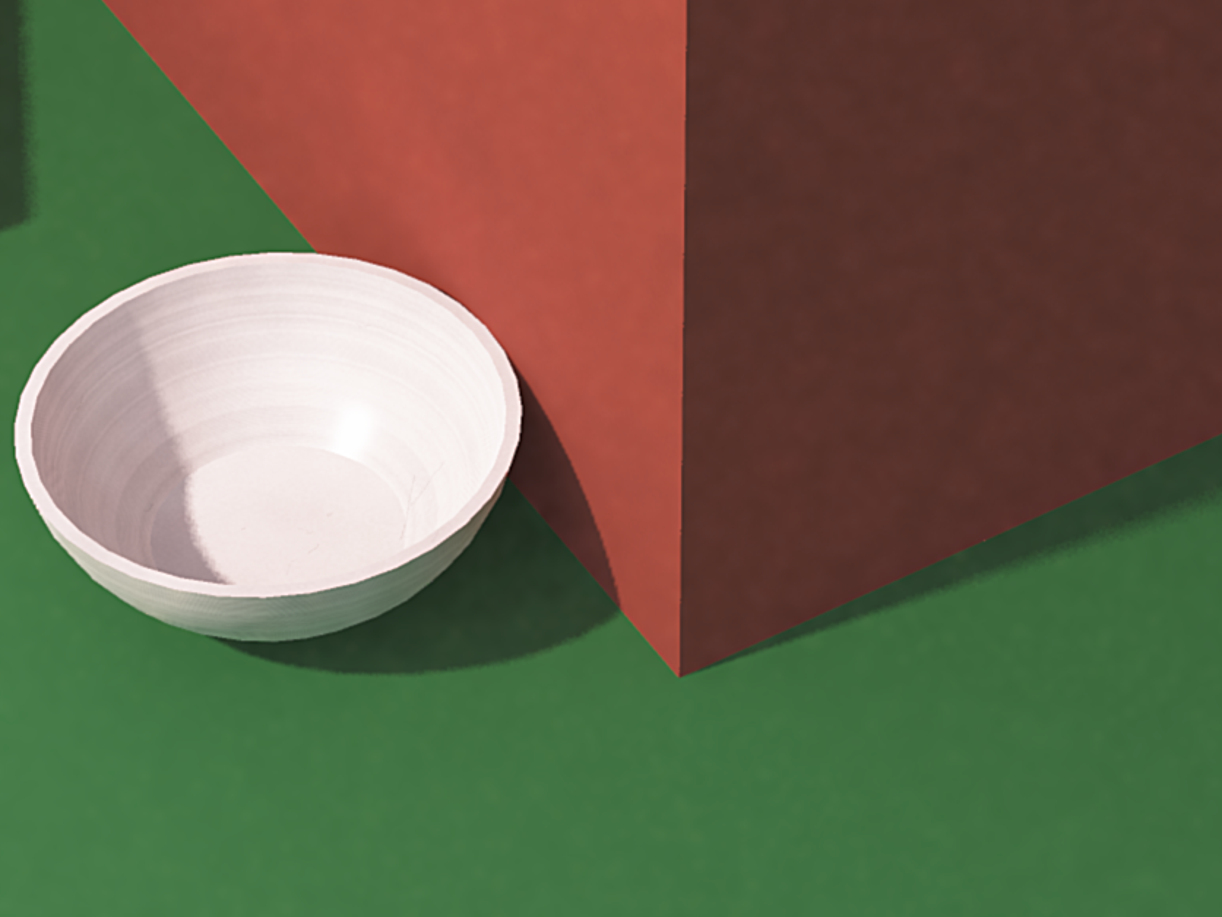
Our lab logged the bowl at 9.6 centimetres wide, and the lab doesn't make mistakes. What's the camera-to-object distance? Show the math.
Actual span = 9.6 cm (from the question)
Edge pixels: (16, 447), (515, 447)
Span in pixels = 515 - 16 = 499 px
Focal length: about 4080 px
Distance from the camera = focal length * actual span / span in pixels = 4080 * 9.6 / 499 = 78.5 cm
